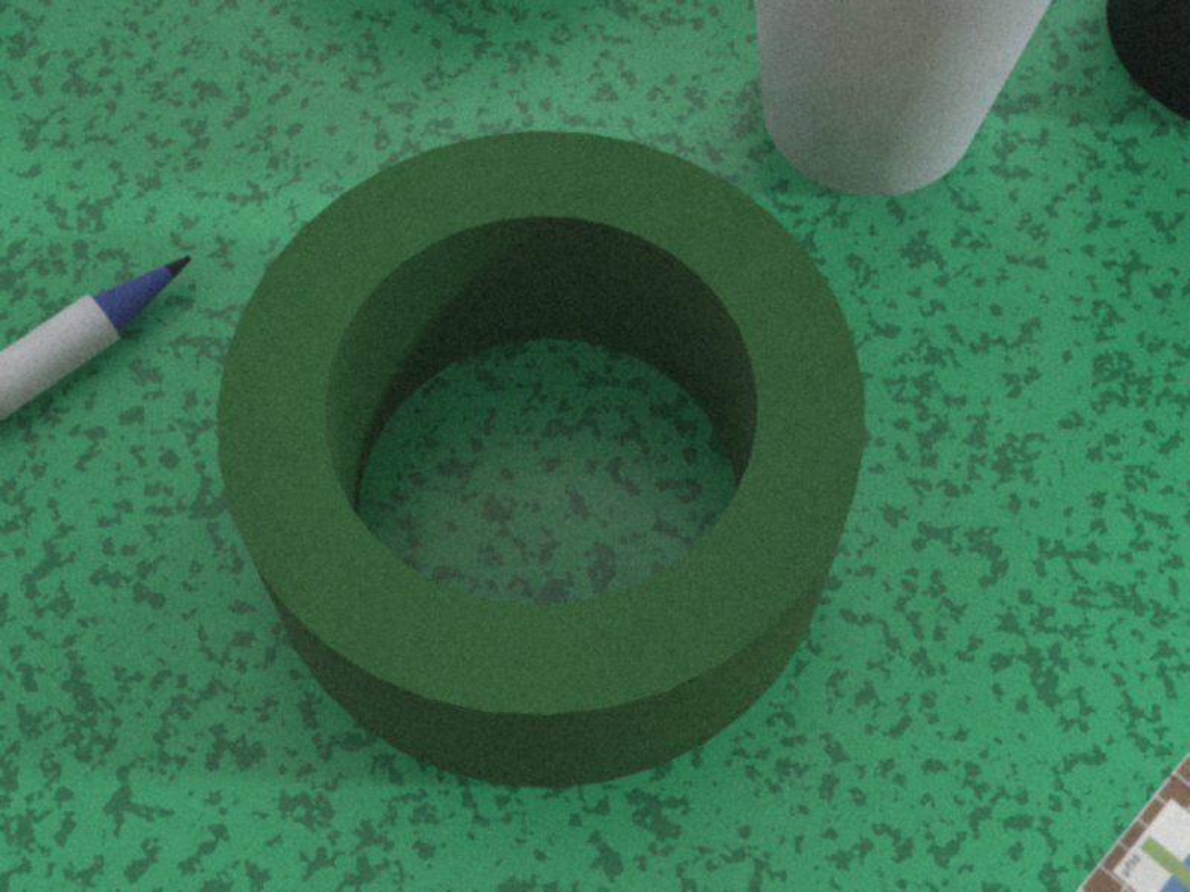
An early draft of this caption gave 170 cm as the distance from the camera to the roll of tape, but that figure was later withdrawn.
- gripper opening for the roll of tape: 11 cm
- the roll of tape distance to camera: 35 cm
